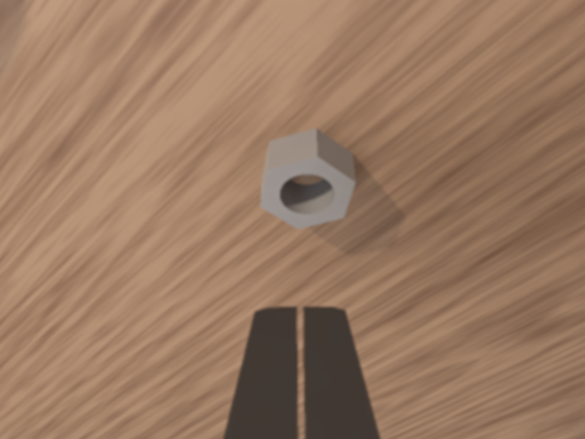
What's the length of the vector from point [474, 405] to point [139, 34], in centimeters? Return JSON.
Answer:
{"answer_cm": 23.1}
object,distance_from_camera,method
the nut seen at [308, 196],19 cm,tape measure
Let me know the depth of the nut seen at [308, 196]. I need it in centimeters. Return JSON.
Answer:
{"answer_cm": 19}
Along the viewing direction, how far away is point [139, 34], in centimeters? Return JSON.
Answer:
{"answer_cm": 15.7}
